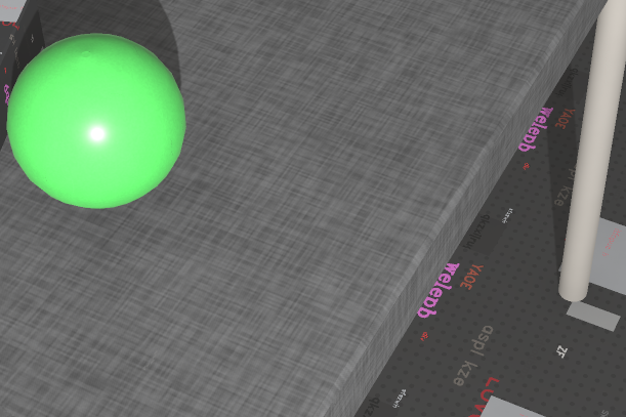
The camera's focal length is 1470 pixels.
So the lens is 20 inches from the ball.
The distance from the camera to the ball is 20 inches.
